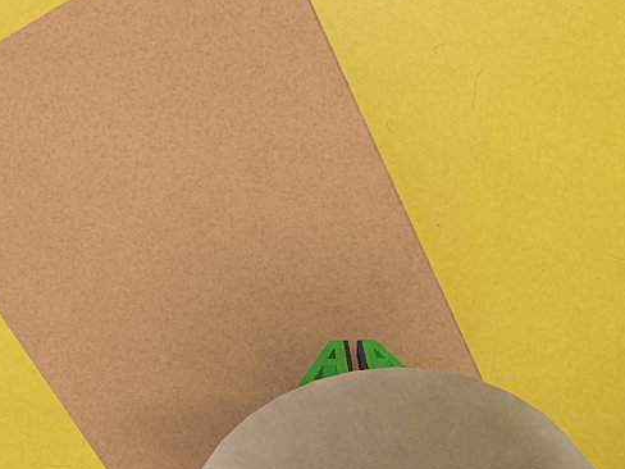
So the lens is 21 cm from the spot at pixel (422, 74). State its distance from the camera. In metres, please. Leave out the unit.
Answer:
0.21
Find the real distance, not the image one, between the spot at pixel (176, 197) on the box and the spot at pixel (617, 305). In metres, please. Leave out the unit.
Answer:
0.238
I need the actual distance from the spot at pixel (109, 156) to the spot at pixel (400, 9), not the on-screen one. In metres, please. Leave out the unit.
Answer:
0.148
